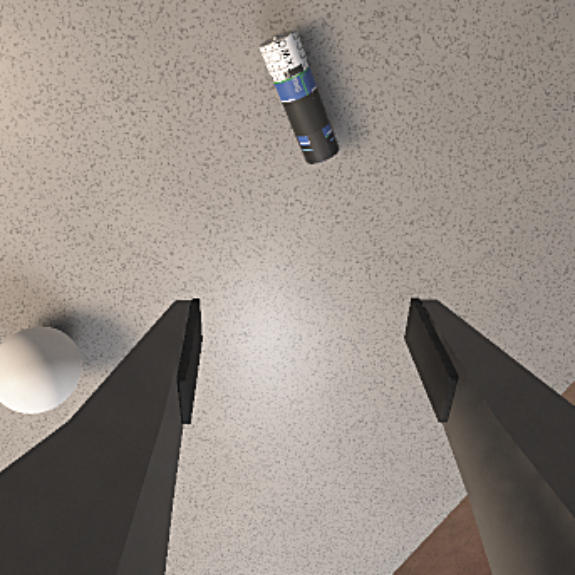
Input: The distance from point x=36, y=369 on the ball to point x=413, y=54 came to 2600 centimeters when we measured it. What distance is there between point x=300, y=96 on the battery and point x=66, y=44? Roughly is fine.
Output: roughly 13 centimeters
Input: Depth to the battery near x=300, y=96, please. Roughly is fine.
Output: roughly 25 centimeters
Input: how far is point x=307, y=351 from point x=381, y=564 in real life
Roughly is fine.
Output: roughly 31 centimeters
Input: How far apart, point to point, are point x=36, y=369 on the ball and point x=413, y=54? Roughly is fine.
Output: 2600 centimeters can't be right. It looks like about 29 centimeters.
